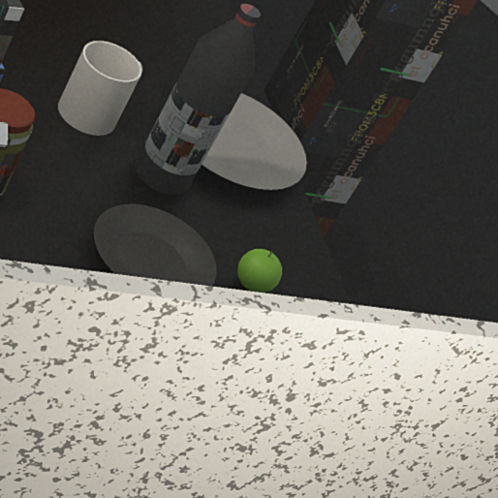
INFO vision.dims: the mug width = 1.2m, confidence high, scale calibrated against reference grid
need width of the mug That 1.2m doesn't fit this picture. I'd estimate 0.09m.
